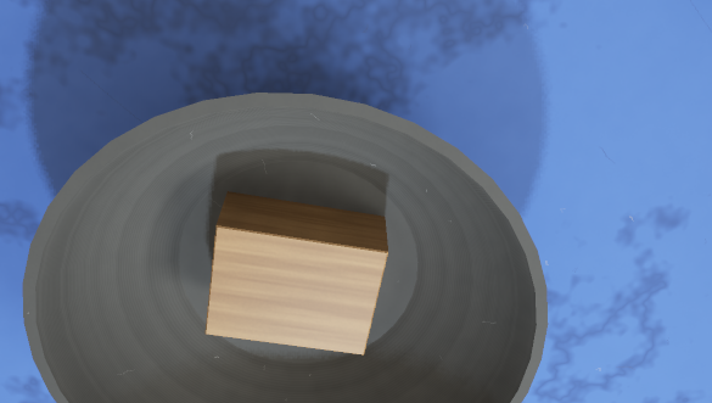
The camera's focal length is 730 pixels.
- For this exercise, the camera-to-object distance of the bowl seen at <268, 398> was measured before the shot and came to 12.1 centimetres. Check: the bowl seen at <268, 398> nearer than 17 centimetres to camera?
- yes
